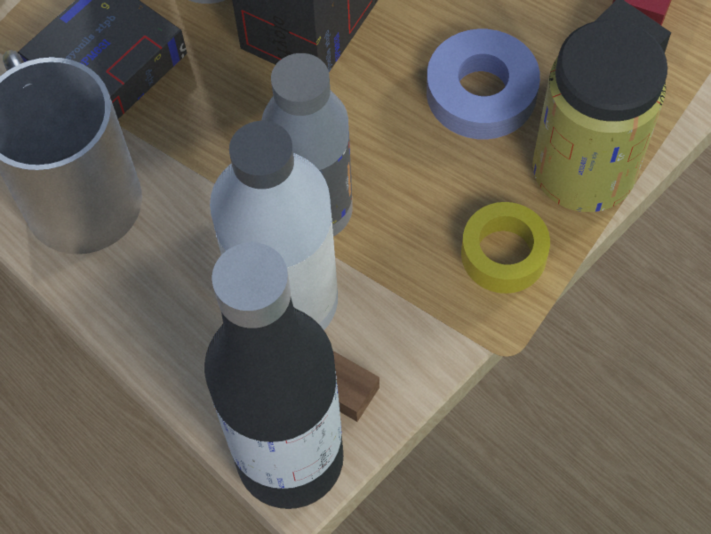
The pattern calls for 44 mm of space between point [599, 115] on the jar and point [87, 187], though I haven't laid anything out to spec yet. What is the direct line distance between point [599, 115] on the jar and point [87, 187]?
282 mm
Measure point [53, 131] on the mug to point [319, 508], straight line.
277 mm
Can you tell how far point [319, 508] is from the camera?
700 mm
